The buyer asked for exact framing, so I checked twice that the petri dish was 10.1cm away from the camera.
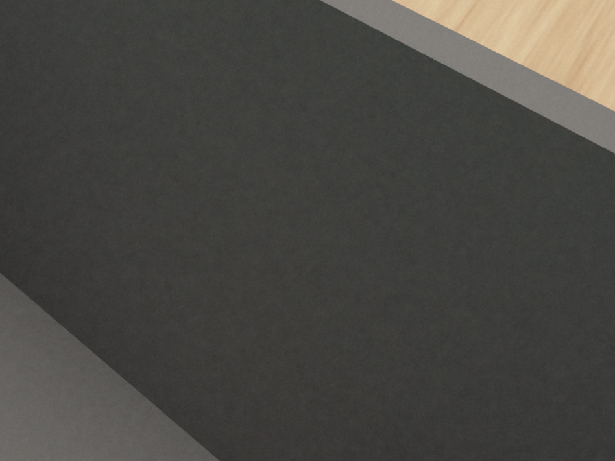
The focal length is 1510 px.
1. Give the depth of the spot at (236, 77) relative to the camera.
34.5cm
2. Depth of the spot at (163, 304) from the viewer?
42.3cm
